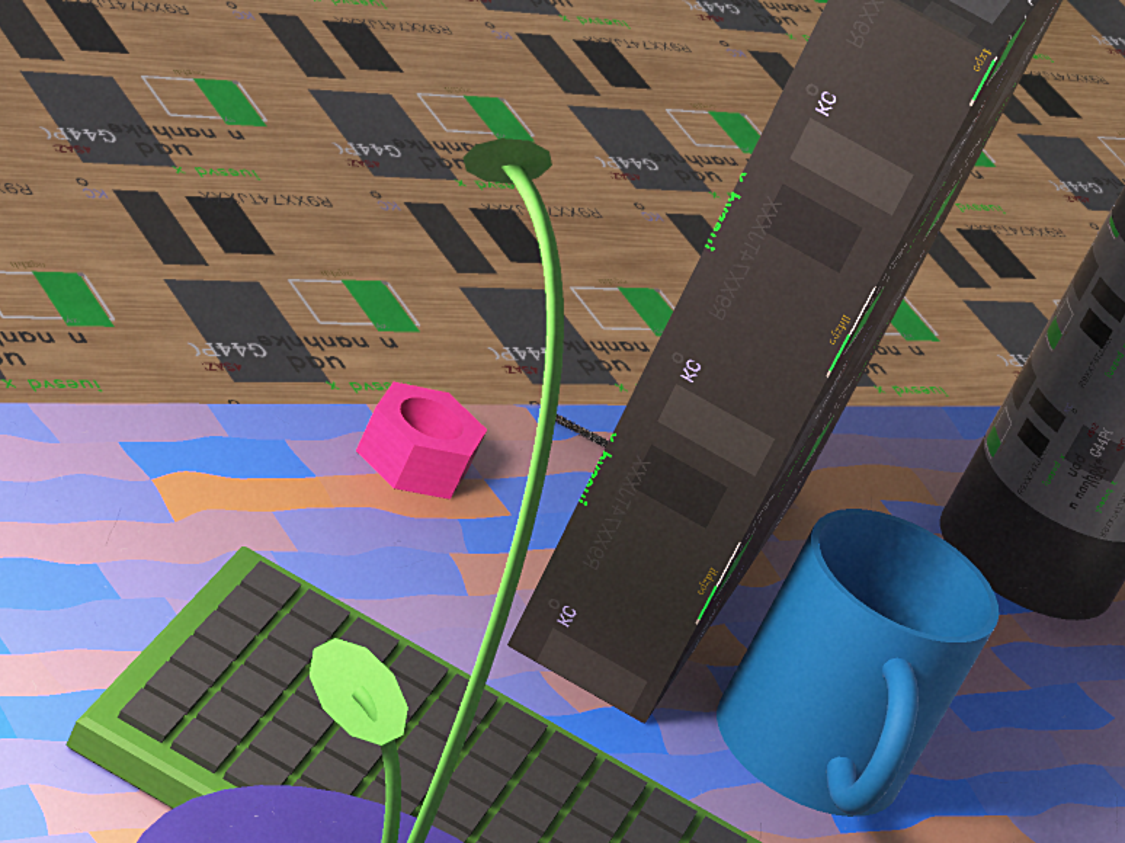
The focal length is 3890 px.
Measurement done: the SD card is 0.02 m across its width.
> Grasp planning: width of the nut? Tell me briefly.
The width across the nut works out to 0.04 m.
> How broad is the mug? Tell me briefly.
The width of the mug is 0.07 m.
